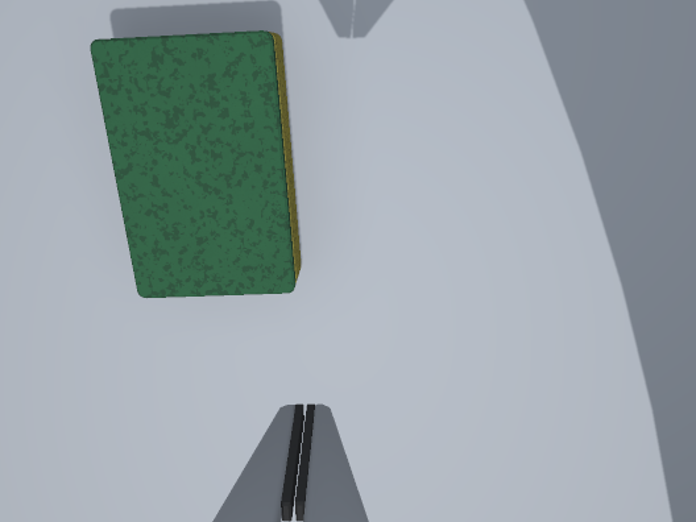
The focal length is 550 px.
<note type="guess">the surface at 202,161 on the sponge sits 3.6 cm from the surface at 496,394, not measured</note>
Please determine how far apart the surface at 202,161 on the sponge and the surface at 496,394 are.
19.7 cm

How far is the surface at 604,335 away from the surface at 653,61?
13.6 cm

